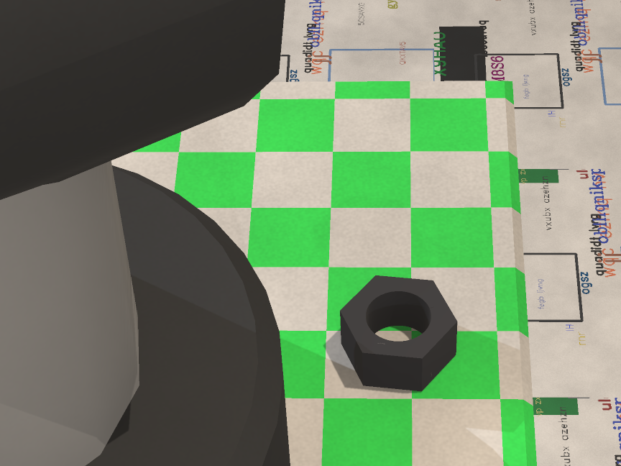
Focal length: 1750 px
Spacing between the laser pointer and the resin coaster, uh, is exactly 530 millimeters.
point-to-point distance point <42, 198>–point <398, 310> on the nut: 116 millimeters.
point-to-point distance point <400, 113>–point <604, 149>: 916 millimeters.
